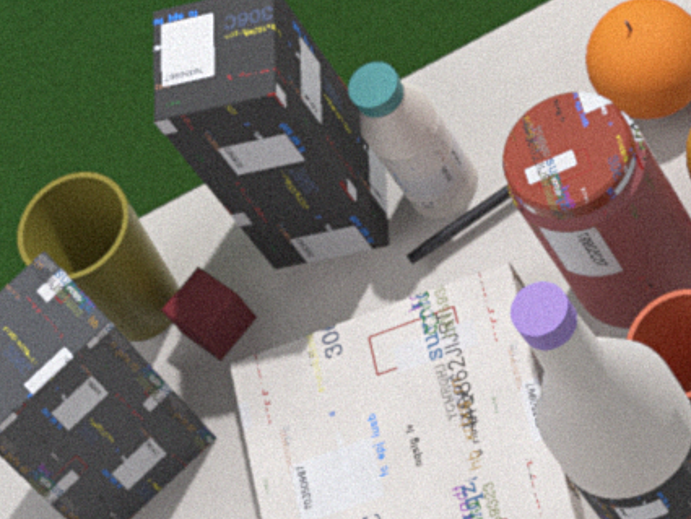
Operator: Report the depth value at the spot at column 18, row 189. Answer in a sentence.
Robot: The distance between the lens and the spot at column 18, row 189 is 285 centimetres.
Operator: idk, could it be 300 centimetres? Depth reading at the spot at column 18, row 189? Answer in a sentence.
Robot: The range from the camera to the spot at column 18, row 189 is 285 centimetres.
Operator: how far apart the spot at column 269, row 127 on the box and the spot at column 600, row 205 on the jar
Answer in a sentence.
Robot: The segment joining the spot at column 269, row 127 on the box and the spot at column 600, row 205 on the jar has a length of 21 centimetres.
